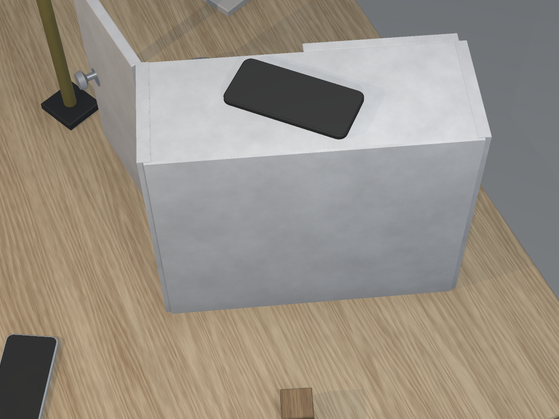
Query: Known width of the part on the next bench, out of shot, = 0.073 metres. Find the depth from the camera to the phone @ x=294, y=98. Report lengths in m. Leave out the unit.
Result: 1.23
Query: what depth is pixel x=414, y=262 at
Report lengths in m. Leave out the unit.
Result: 1.4
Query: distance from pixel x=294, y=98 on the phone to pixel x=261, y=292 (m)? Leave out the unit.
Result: 0.32
